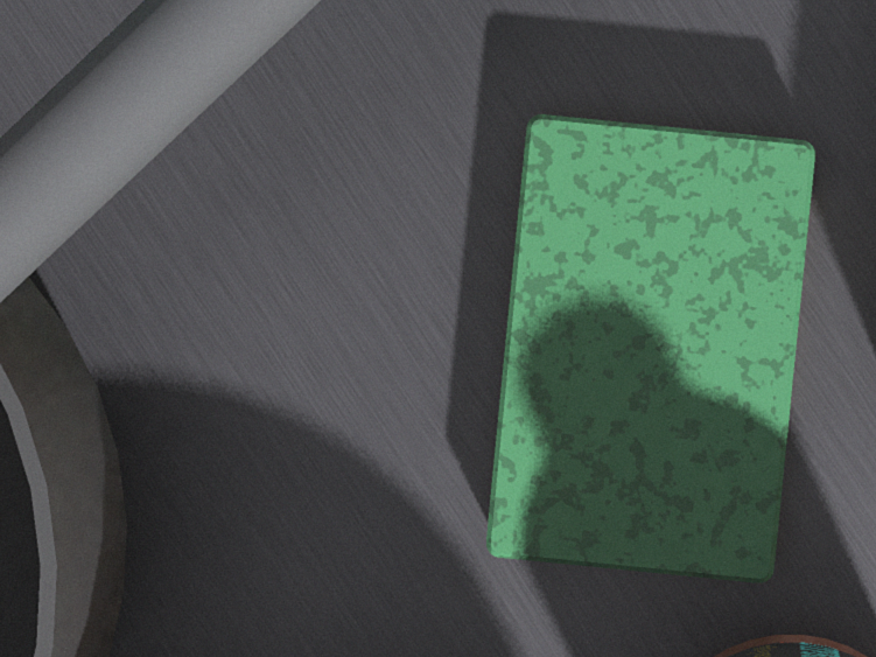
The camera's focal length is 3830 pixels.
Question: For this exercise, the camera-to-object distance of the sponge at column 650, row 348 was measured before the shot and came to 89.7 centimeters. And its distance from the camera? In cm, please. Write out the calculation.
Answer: Depth ≈ 89.7 cm (from the question)
There's nothing to calculate: the depth is 89.7 cm.
